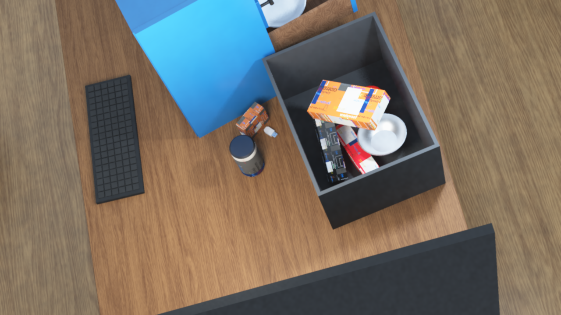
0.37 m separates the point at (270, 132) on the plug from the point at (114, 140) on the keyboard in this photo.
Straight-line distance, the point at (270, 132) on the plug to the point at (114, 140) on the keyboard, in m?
0.37 m
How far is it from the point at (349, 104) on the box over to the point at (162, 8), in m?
0.44 m
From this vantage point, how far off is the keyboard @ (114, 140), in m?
2.52 m
